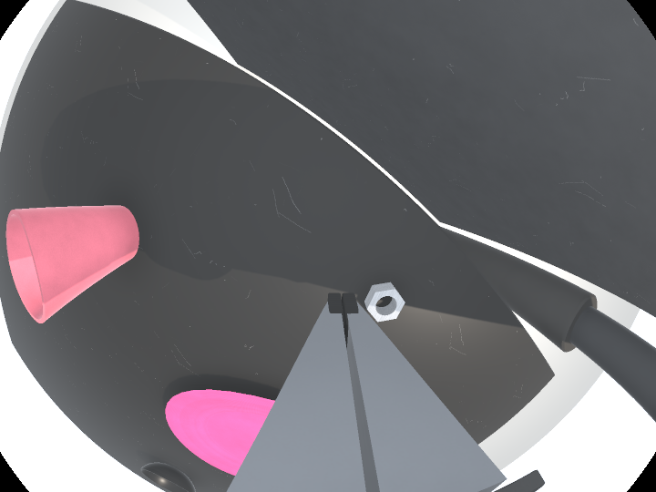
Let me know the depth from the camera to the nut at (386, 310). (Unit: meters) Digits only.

0.181

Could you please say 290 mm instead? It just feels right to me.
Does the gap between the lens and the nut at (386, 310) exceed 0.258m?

no

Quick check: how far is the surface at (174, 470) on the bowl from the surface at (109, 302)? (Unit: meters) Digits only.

0.43

